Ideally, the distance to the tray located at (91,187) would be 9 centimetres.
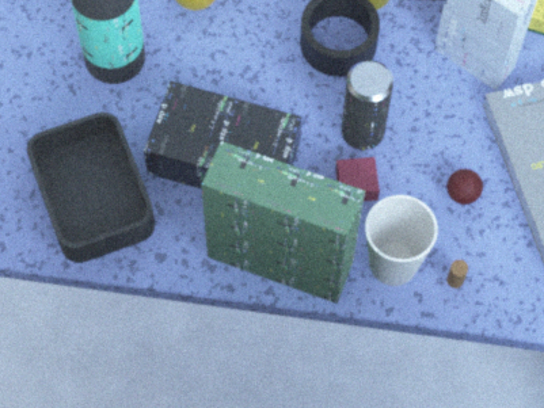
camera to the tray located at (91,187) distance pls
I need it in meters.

1.73

